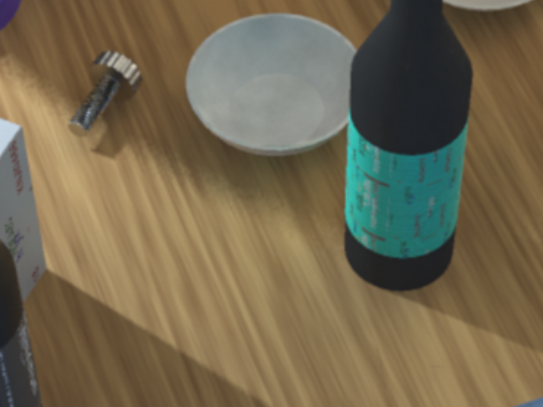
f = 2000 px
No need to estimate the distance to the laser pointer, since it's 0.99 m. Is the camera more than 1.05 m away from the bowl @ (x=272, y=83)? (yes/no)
Yes
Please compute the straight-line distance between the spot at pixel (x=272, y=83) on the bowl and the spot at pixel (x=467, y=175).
0.16 m
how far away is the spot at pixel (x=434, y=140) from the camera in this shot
1.25 m
